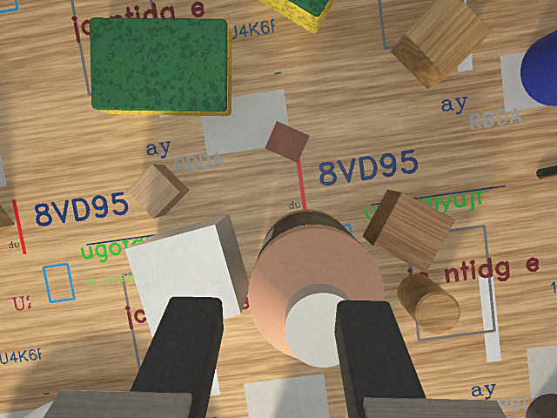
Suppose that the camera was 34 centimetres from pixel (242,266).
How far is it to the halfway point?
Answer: 17 centimetres
